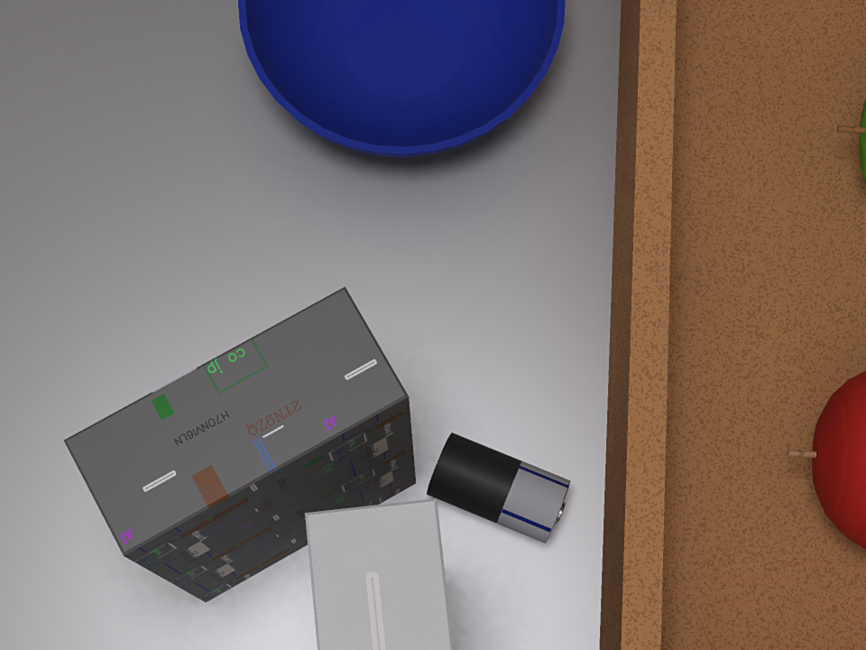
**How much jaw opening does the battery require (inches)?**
Approx. 1in

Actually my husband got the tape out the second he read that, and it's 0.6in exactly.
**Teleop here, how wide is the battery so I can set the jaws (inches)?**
0.6in

